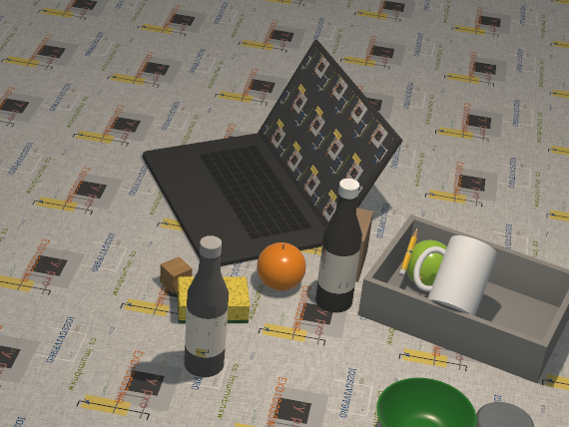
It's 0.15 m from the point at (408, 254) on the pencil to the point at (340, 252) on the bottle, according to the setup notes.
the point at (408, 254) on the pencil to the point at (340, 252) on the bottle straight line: 0.15 m
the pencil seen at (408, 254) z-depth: 2.06 m
